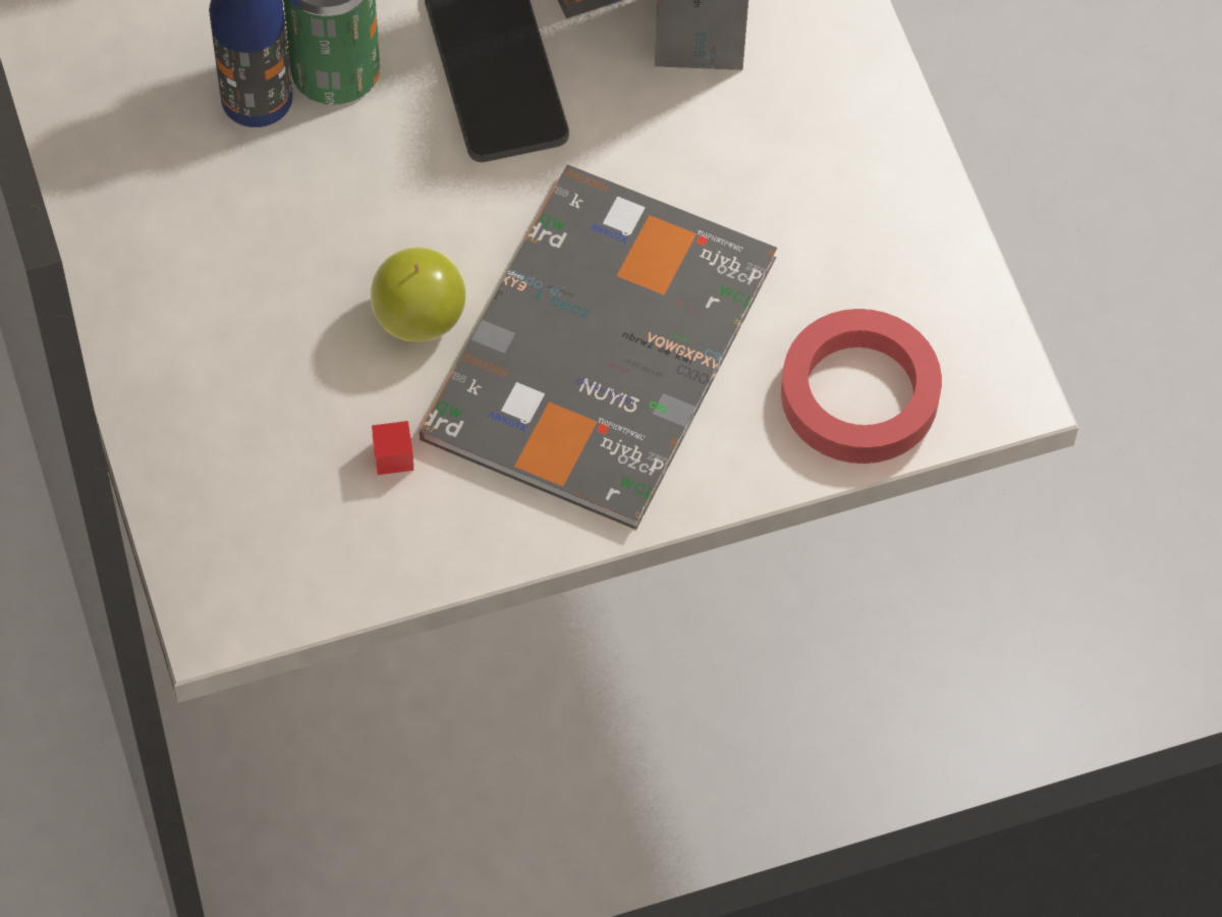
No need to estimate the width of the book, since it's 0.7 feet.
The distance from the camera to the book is 10.9 feet.
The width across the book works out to 0.7 feet.
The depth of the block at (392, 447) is 10.6 feet.
